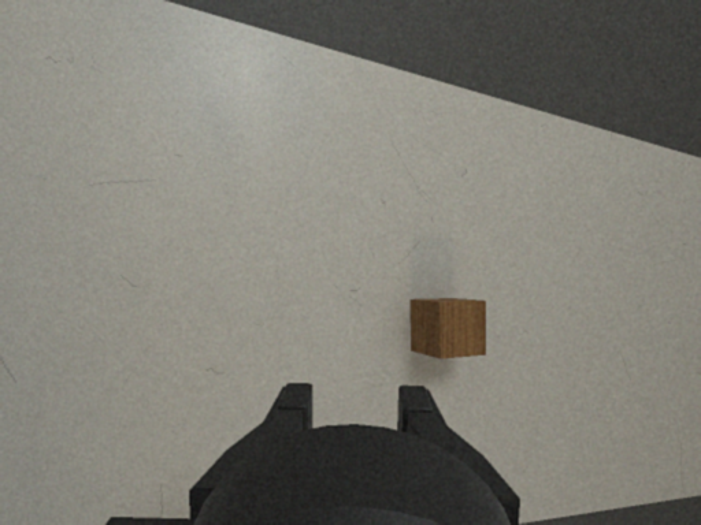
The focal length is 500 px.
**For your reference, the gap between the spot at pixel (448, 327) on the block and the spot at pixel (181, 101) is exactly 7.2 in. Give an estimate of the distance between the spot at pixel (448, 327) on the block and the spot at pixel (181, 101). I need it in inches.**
7.2

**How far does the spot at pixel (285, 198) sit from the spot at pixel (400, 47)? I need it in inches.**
4.8

